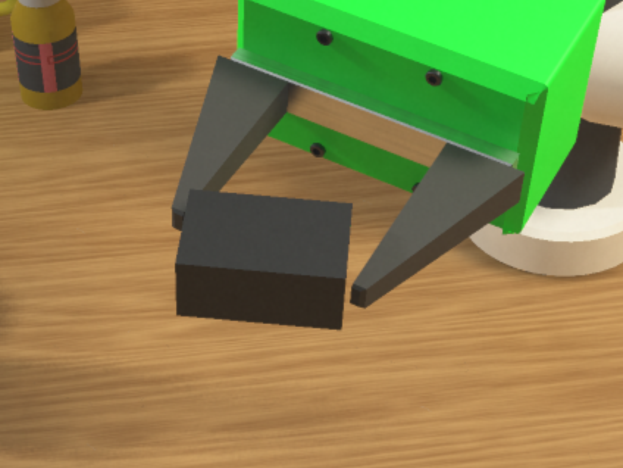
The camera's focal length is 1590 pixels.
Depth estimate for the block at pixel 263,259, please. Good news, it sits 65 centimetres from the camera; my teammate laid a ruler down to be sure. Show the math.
Distance from the camera = 65.0 cm, as given
Answer: 65.0 cm
